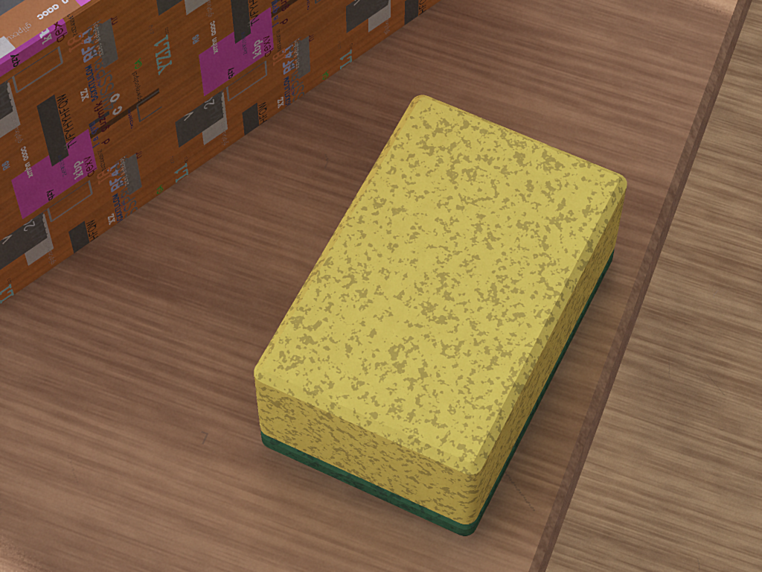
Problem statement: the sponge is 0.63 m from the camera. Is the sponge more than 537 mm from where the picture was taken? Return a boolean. true
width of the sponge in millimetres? roughly 85 mm
